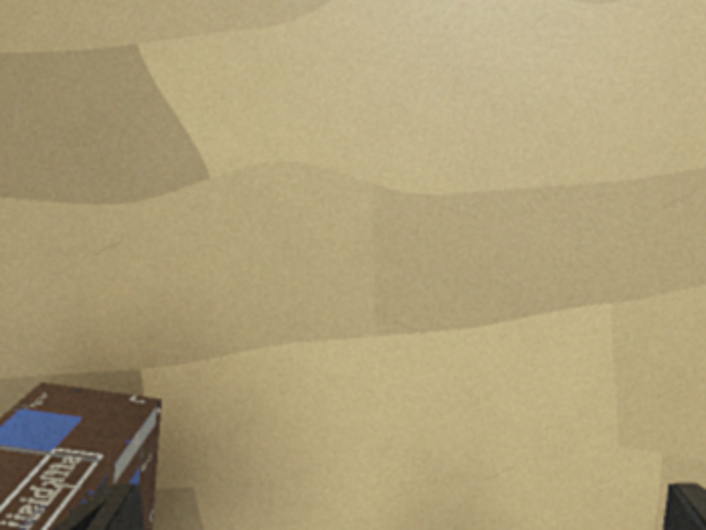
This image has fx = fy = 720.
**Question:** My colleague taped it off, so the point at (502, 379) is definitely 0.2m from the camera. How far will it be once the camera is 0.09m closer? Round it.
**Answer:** 0.11m

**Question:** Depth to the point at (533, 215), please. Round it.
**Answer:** 0.19m

